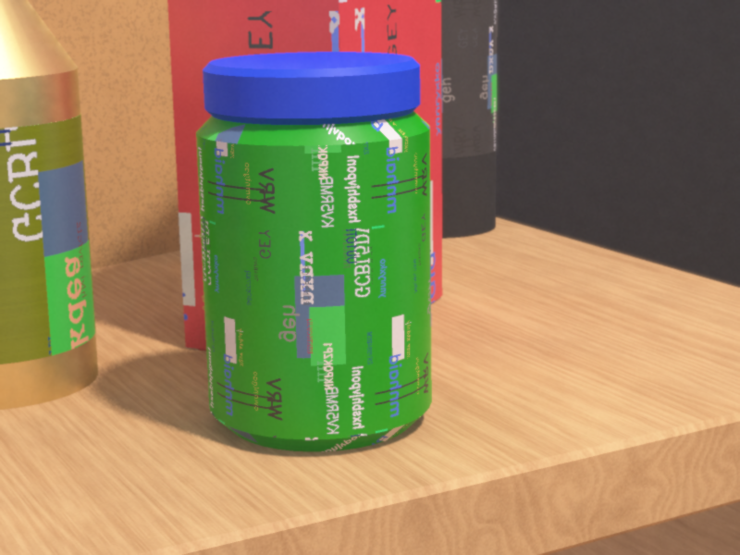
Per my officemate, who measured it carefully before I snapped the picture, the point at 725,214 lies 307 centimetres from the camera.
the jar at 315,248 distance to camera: 37.2 centimetres
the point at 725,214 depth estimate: 307 centimetres
